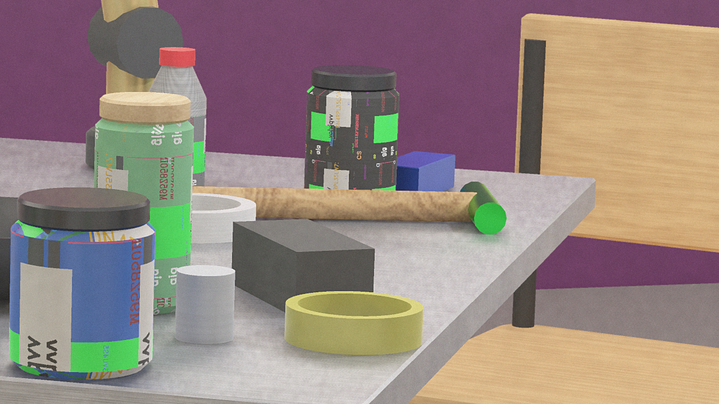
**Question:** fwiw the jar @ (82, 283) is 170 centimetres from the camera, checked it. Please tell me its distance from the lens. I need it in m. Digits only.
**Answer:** 1.7

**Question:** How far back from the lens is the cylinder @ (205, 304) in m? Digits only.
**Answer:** 1.83

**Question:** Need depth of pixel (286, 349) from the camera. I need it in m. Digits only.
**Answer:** 1.82

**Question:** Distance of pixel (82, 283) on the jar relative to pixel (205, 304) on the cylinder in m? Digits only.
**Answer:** 0.14

